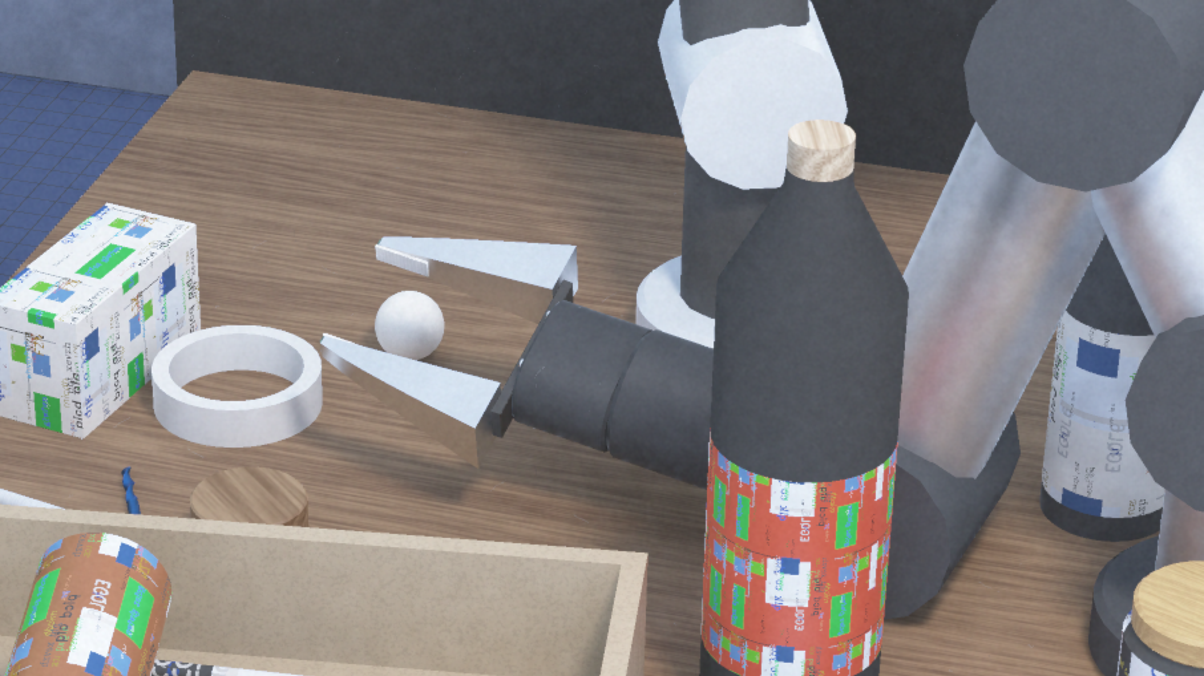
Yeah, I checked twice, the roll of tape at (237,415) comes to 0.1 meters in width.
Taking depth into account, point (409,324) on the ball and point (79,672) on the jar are 0.5 meters apart.
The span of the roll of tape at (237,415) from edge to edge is 0.1 meters.
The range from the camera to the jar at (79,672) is 1.7 meters.
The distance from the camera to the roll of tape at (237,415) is 2.1 meters.
